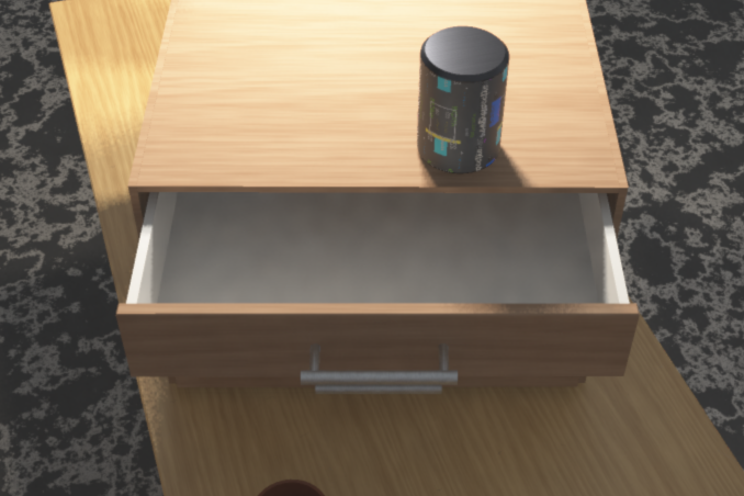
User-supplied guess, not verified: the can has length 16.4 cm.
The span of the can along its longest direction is 12.5 cm.
